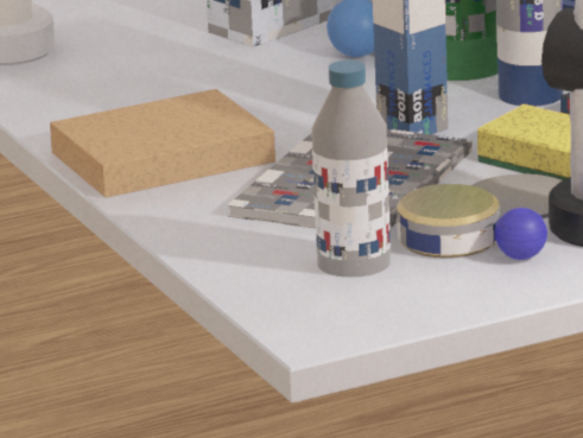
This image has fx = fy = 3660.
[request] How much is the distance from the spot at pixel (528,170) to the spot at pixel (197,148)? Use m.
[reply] About 0.29 metres
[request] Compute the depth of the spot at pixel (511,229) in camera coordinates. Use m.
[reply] About 2.98 metres
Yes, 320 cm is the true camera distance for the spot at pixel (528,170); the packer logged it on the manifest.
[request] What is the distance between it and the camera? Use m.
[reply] 3.2 metres
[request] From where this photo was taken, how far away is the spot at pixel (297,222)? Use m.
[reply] About 3.12 metres
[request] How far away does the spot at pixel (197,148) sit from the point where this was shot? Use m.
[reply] About 3.22 metres
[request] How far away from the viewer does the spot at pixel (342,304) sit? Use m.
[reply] About 2.96 metres
